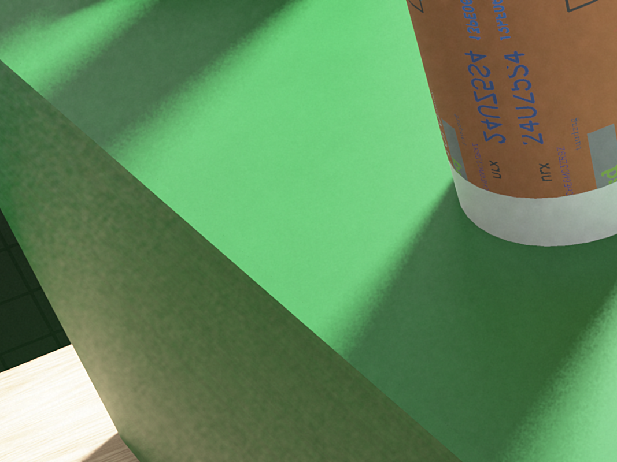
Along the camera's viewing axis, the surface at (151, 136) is 0.418 meters out.
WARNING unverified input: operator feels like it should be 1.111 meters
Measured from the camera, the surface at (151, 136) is 0.418 meters away.
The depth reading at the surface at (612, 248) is 0.324 meters.
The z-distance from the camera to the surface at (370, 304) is 0.332 meters.
